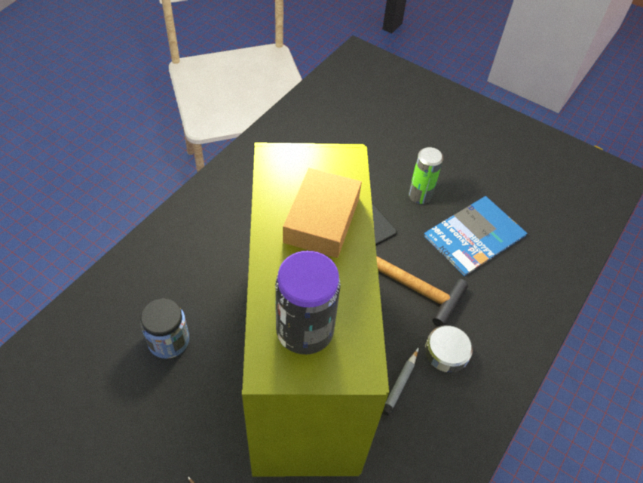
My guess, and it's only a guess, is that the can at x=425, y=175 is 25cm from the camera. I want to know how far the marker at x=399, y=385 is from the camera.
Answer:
Roughly 116cm.
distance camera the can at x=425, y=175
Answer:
Roughly 136cm.
